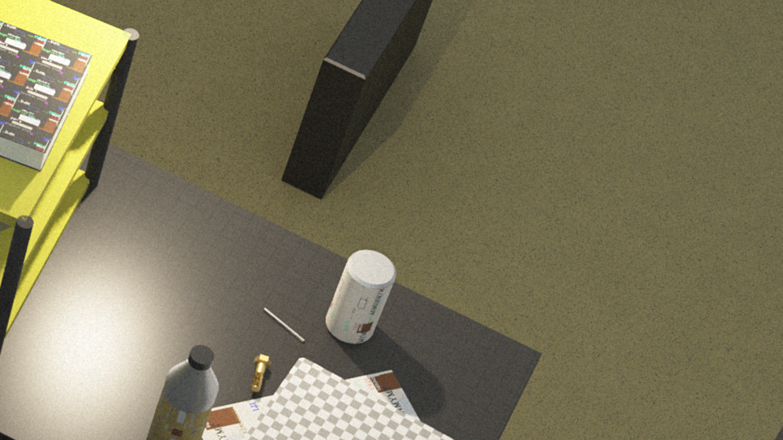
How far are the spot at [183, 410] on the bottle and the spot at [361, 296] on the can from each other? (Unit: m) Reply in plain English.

Just about 0.34 meters.

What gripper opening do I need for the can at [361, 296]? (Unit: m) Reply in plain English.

I'd say 0.06 meters.

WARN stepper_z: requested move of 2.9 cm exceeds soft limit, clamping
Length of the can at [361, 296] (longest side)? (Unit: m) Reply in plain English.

Maybe 0.13 meters.

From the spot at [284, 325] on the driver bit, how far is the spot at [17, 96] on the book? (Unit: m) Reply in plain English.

I get 0.52 meters.

